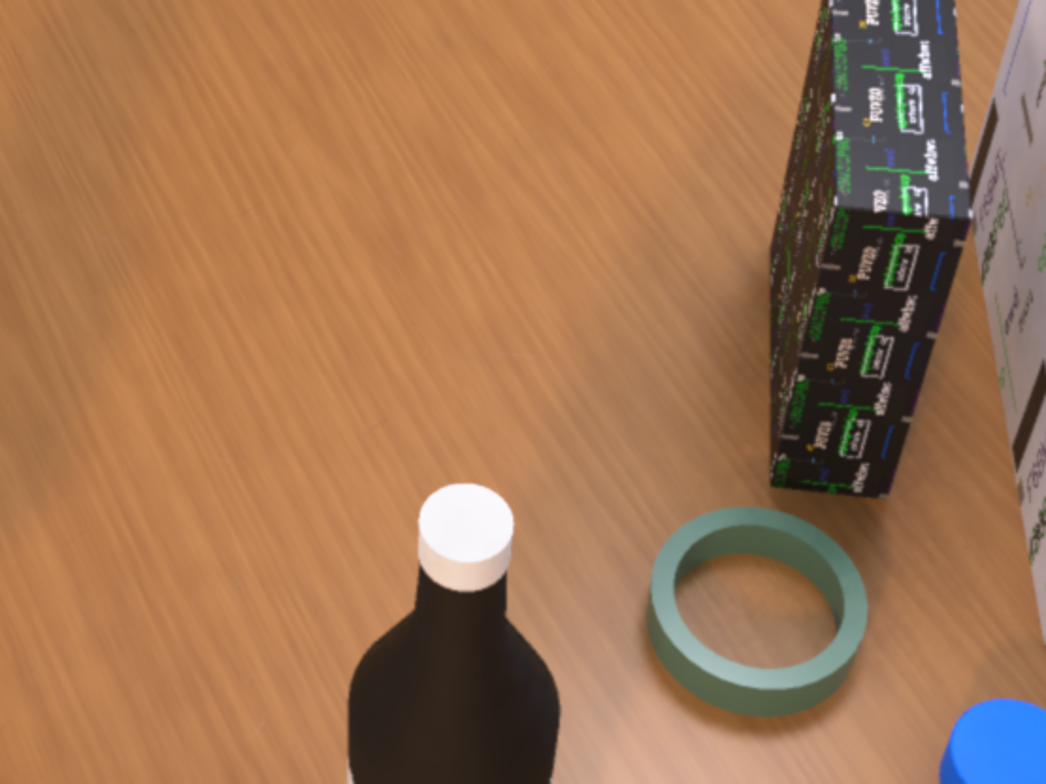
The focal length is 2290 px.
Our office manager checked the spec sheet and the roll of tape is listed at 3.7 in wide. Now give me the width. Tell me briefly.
Based on your figure, 3.7 in.
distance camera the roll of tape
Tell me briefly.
It's 39.3 in away.
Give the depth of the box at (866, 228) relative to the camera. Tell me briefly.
It's 37.5 in away.
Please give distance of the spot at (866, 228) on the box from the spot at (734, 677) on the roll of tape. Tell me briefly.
I get 8.1 in.
